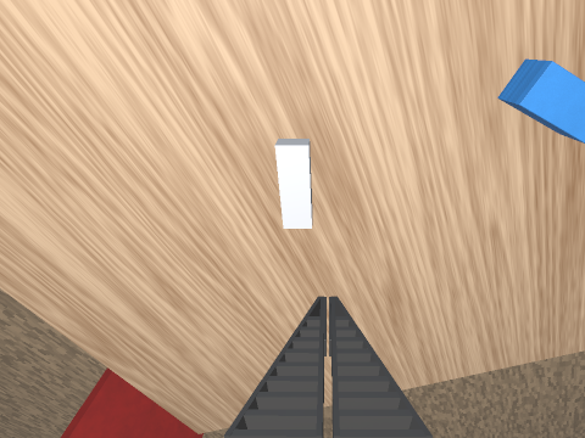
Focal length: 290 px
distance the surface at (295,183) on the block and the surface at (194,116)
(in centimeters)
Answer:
~8.4 cm
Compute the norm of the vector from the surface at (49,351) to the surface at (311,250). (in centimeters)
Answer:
~197.9 cm
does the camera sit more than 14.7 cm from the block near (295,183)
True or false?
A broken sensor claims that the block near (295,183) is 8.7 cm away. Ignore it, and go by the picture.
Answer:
True
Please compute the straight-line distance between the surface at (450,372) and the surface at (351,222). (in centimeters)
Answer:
~26.2 cm
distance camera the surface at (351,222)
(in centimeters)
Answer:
~24.4 cm
